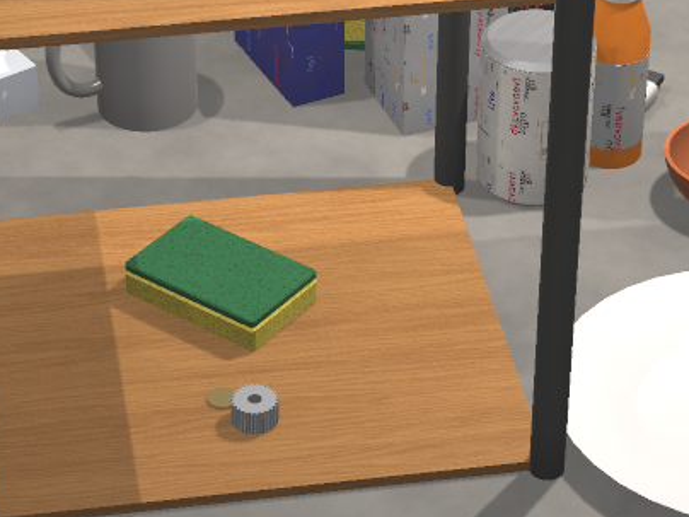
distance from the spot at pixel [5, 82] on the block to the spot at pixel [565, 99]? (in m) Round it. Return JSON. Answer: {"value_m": 0.6}
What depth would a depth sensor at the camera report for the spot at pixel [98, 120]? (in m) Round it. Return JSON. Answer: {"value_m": 1.9}
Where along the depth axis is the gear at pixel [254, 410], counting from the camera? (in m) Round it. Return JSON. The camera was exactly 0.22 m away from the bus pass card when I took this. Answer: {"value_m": 1.6}
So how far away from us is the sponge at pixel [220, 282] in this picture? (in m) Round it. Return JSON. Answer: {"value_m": 1.7}
